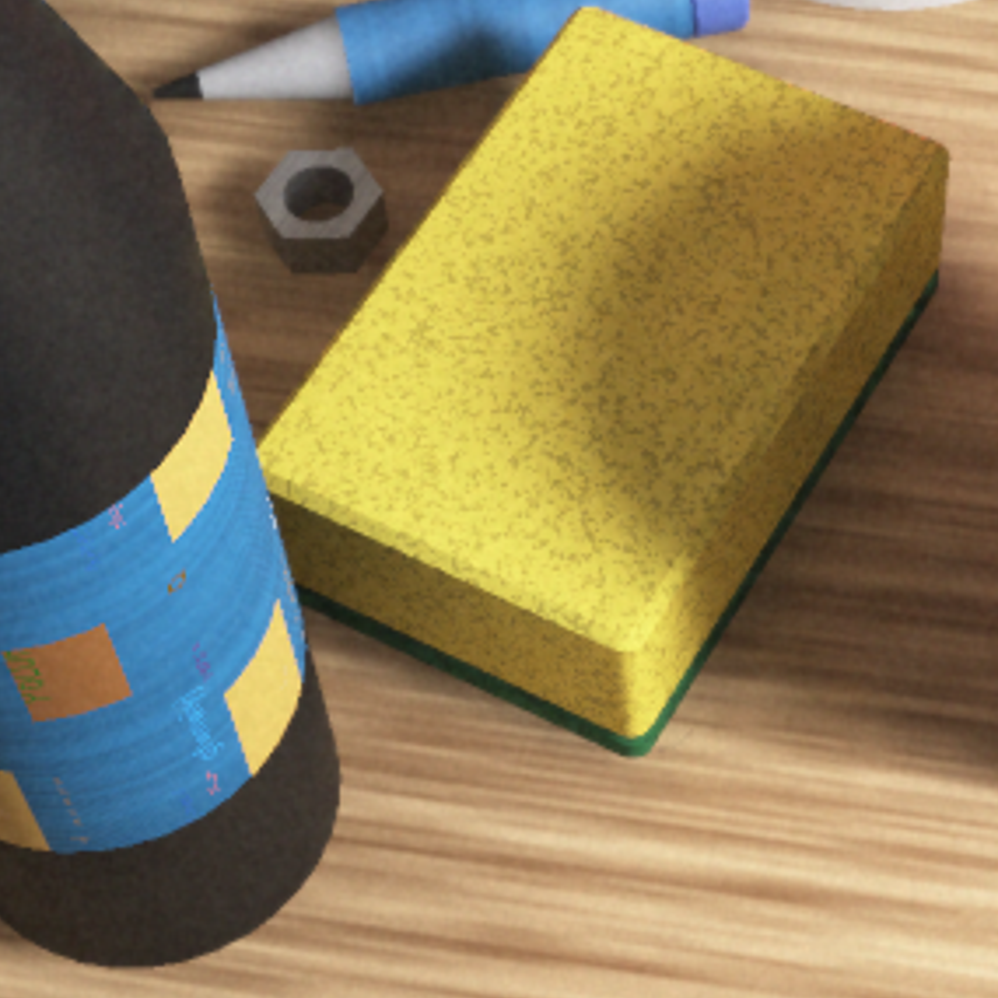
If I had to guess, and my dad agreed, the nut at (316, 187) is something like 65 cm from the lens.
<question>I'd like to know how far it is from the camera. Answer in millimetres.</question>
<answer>485</answer>
